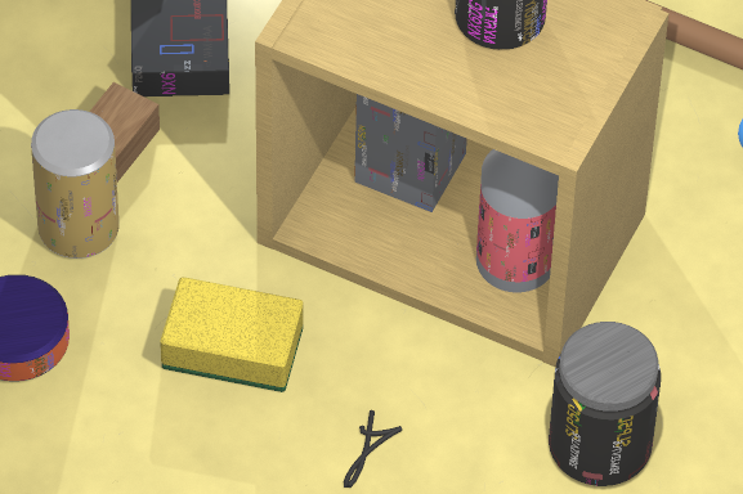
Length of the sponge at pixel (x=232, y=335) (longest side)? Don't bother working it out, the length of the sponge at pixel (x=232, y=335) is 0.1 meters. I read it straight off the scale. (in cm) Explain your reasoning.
True size = 10.0 cm (given)
Answer: 10.0 cm
